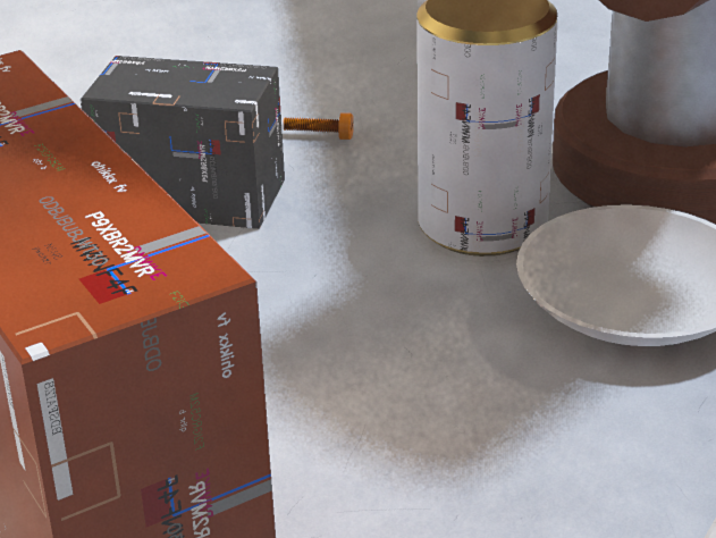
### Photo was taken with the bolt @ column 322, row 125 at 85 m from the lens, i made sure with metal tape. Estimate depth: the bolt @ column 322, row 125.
About 85 centimeters, going by the photo. Is 85 m a typo?

